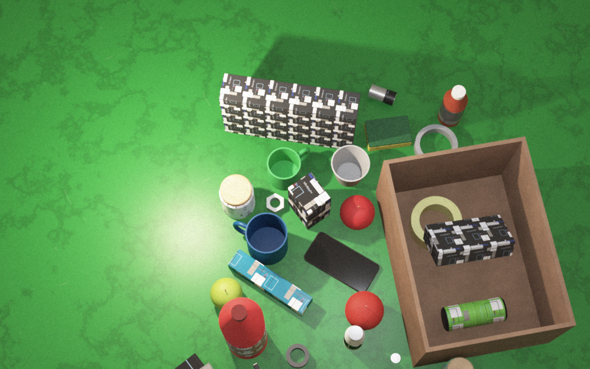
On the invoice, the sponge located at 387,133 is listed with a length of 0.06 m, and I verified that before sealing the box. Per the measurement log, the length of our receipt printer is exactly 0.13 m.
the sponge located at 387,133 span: 0.06 m
